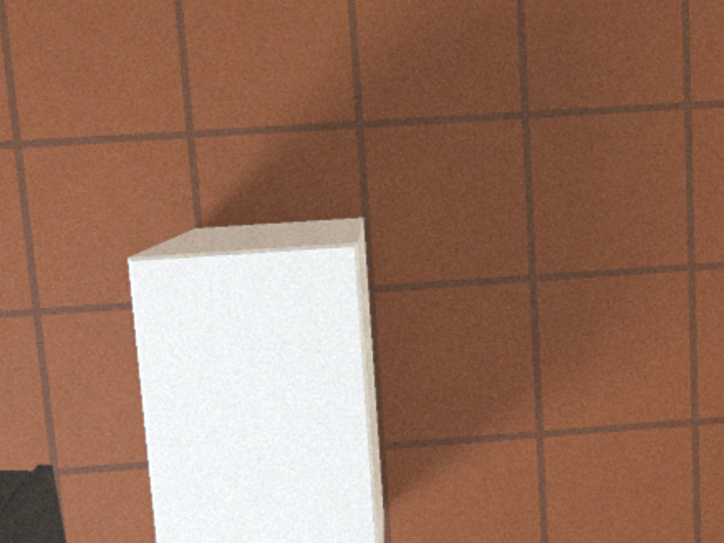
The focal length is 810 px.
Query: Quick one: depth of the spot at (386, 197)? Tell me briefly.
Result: About 23 cm.
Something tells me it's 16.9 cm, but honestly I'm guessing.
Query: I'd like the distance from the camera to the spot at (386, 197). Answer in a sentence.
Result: I'd estimate 23 cm.
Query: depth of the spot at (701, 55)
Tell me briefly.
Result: Somewhere near 22.2 cm.
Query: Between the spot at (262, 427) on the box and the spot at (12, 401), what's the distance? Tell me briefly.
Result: ~10.3 cm
